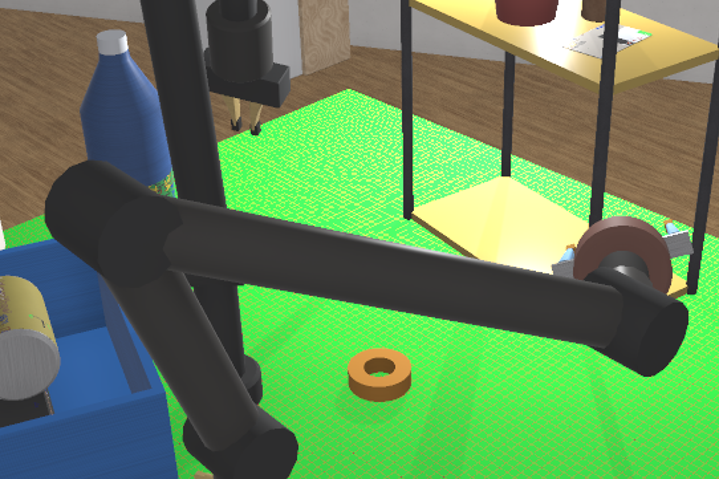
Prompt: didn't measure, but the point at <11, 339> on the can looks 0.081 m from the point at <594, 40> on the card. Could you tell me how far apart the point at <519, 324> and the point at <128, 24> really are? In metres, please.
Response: 3.934

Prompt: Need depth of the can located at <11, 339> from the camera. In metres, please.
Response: 1.016

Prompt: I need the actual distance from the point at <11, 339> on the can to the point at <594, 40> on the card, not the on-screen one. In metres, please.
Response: 0.635

